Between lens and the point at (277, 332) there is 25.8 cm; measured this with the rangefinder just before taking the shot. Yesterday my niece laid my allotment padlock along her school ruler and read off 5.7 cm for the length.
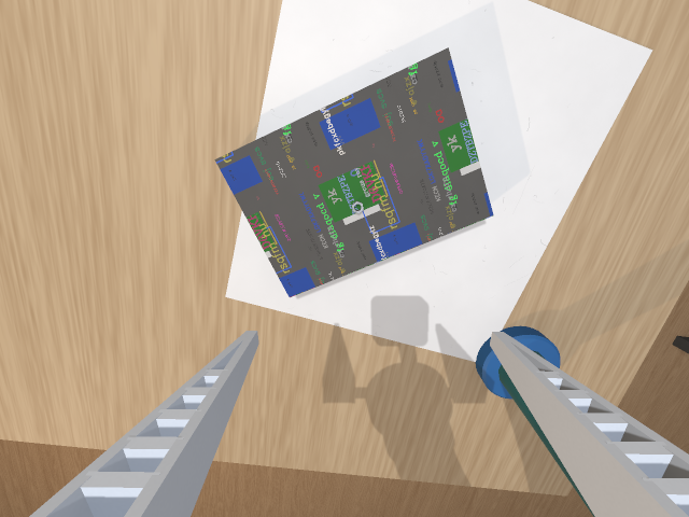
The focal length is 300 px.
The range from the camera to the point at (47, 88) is 19.7 cm.
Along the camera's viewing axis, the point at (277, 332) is 25.8 cm out.
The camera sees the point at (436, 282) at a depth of 24.3 cm.
